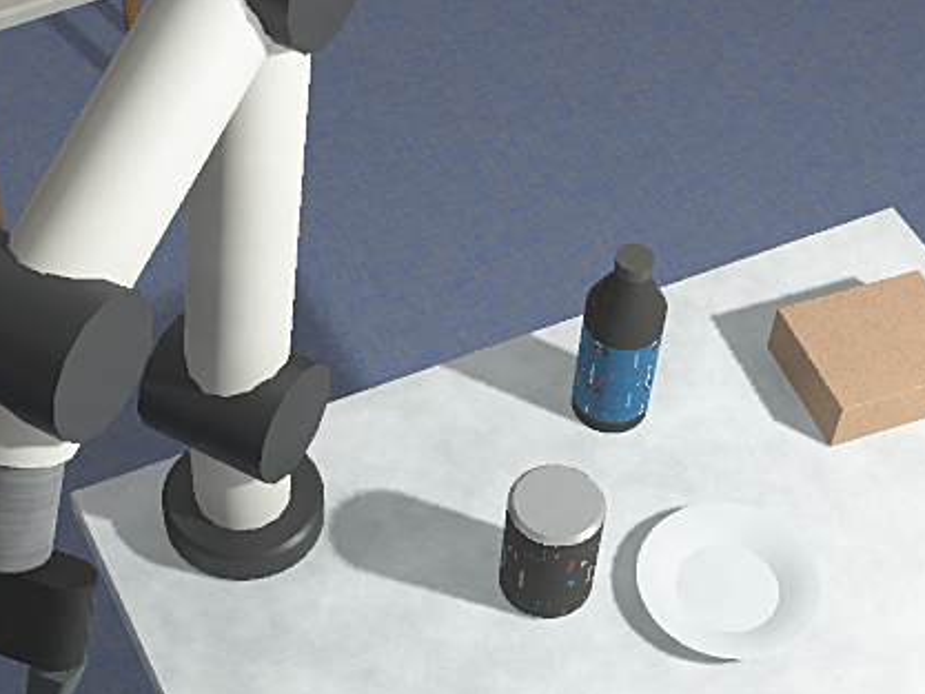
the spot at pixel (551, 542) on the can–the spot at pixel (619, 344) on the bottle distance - 0.2 metres.
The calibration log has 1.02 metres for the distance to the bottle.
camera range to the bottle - 1.02 metres.
